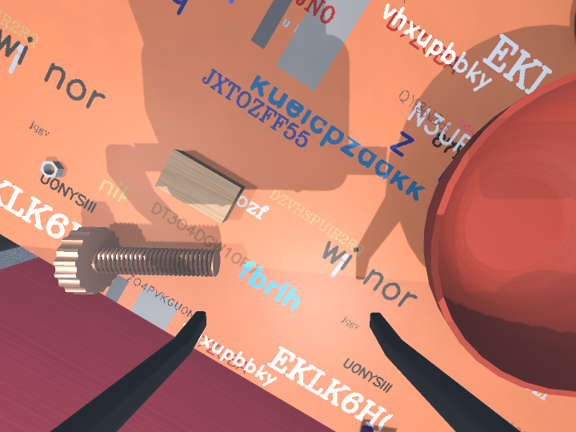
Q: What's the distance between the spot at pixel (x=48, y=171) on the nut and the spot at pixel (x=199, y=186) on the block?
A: 99 mm
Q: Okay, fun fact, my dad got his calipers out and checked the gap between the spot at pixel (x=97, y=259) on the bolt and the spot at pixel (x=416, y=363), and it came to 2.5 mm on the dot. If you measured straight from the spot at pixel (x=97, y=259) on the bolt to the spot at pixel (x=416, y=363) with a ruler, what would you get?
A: About 165 mm, going by the photo. Is 2.5 mm a typo?
